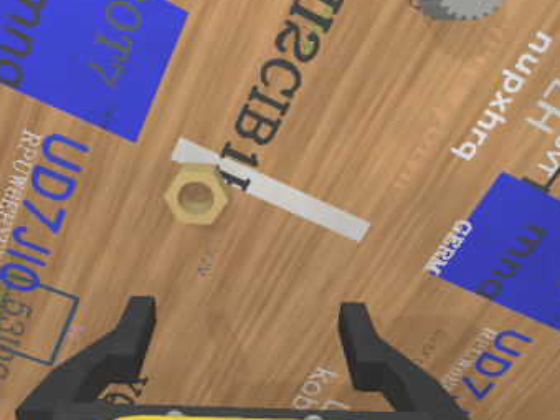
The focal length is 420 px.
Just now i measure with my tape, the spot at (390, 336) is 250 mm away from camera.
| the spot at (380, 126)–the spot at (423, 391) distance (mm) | 114 |
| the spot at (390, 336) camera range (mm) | 250 |
